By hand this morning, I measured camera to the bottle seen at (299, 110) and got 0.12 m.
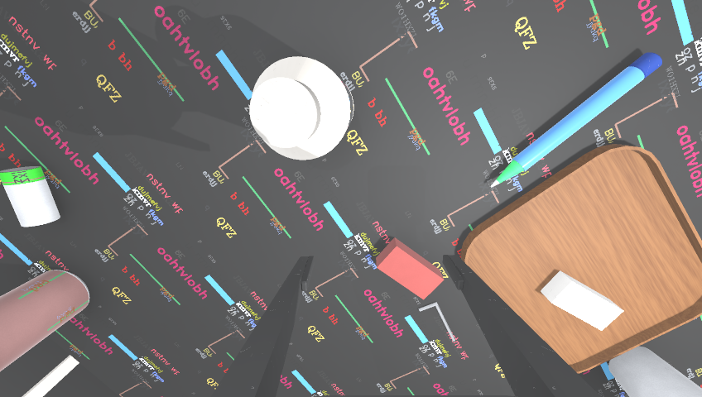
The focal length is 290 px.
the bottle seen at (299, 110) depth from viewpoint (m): 0.12
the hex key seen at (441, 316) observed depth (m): 0.284
